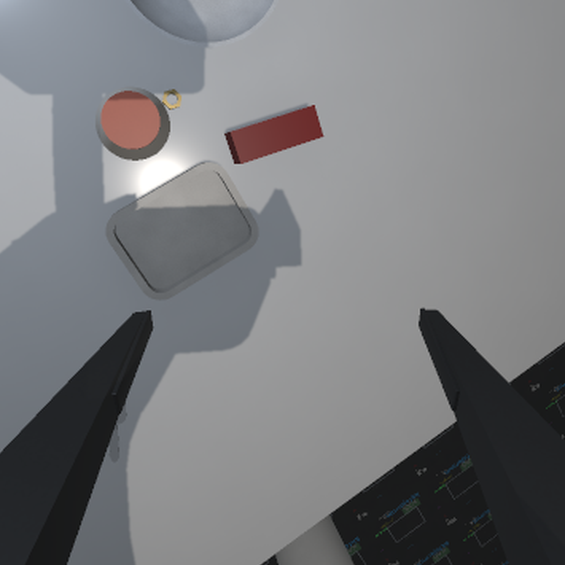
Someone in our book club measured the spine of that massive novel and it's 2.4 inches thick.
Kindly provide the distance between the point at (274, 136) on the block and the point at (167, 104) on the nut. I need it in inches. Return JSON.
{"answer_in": 3}
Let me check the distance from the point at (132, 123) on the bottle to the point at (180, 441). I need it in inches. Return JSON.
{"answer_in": 11}
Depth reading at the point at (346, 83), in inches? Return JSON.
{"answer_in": 16}
